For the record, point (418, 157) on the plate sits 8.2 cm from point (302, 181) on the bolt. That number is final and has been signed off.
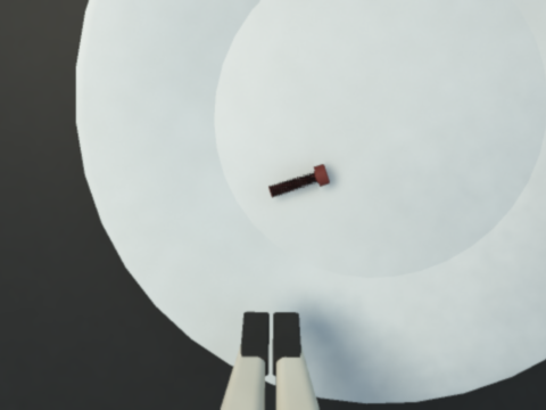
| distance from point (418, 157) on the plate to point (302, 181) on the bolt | 8.2 cm. |
